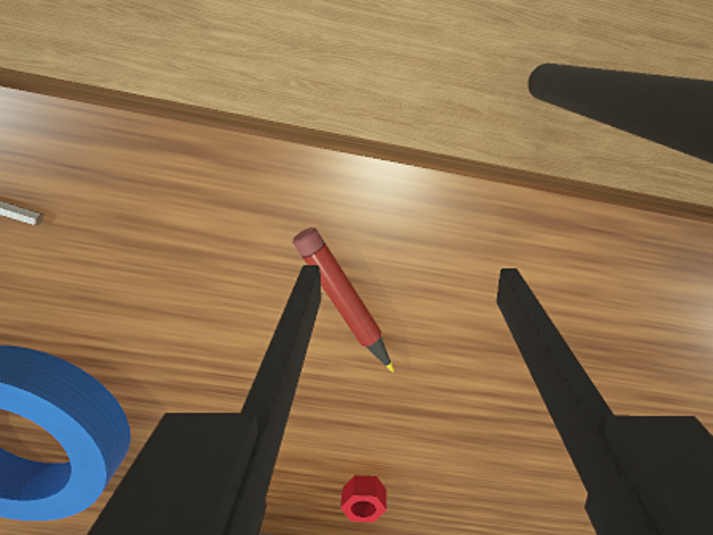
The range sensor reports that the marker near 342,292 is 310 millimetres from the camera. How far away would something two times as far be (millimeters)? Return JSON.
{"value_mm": 620}

